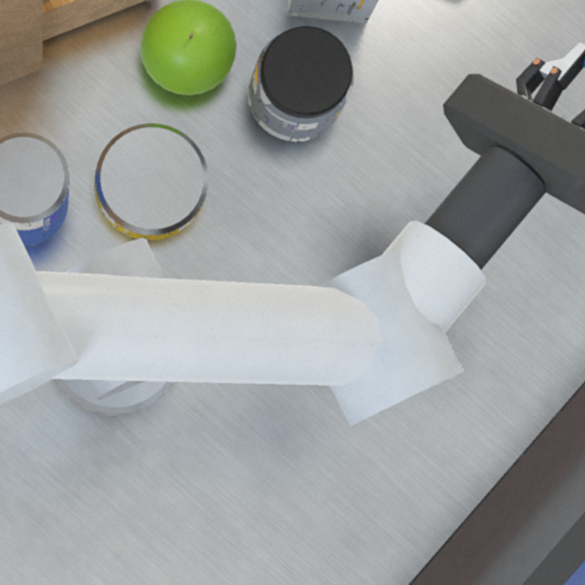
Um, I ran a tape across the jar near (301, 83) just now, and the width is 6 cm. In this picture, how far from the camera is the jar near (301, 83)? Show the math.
Physical size = 6.0 cm (your figure)
Edge pixels: (257, 62), (343, 105)
Size in the image = √((343 − 257)² + (105 − 62)²) = 96 px
Focal length ≈ 2700 px
Distance from the camera = focal length × physical size ÷ size in the image = 2700 × 6.0 ÷ 96 = 168.8 cm
